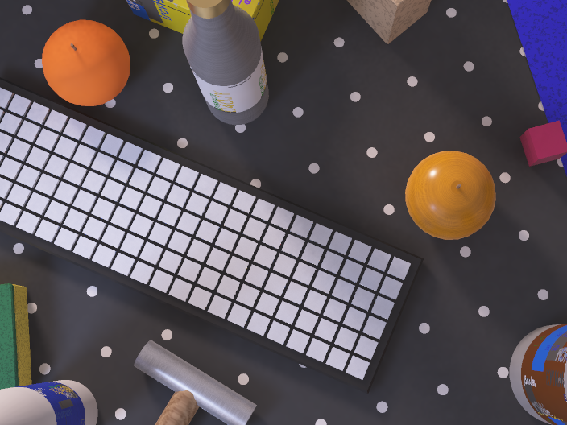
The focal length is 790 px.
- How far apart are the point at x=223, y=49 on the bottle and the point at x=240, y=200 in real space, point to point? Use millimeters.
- 173 mm
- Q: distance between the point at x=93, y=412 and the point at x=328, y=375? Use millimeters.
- 207 mm
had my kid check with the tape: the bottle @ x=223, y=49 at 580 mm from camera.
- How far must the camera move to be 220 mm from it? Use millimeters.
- 360 mm
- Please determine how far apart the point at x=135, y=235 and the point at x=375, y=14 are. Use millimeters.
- 295 mm
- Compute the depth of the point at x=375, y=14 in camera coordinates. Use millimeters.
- 719 mm
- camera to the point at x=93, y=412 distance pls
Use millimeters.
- 690 mm
